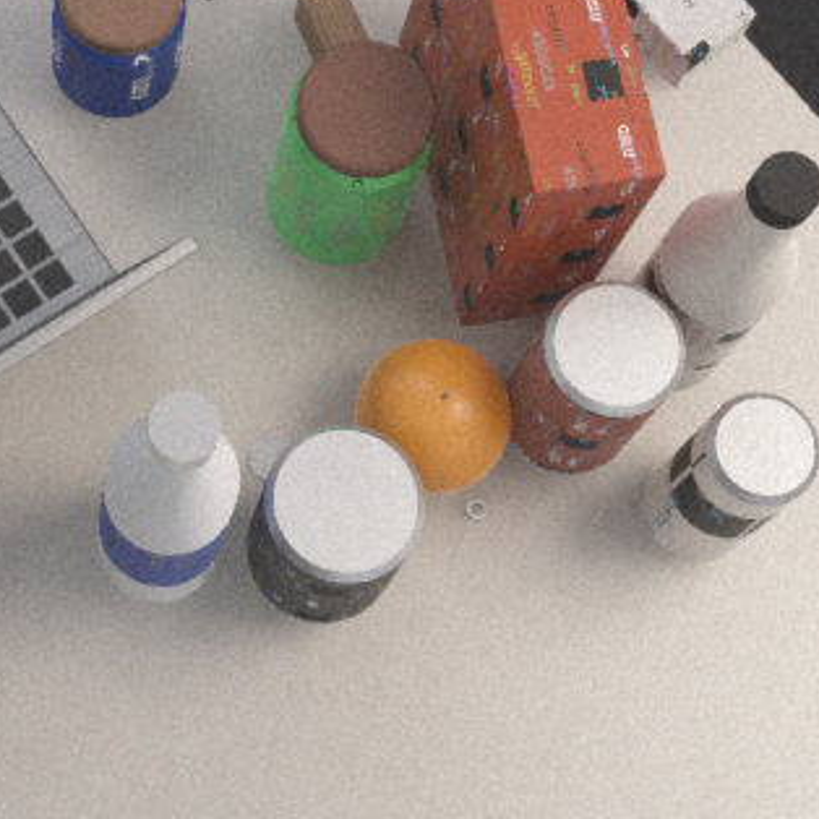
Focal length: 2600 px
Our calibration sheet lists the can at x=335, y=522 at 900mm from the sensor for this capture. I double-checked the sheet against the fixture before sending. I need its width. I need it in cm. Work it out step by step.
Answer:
Depth ≈ 90.0 cm (your figure)
Edges: (260, 494), (408, 553)
Span in pixels = √((408 − 260)² + (553 − 494)²) = 159 px
True span = depth × span in pixels ÷ focal length = 90.0 × 159 ÷ 2600 = 5.5 cm
